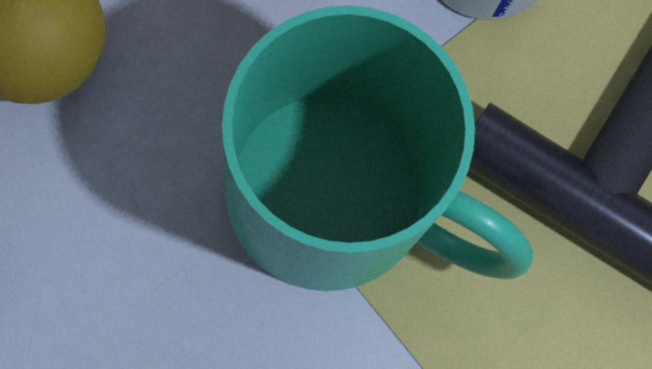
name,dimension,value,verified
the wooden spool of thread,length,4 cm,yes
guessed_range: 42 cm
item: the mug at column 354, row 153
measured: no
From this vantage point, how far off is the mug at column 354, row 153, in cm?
54 centimeters
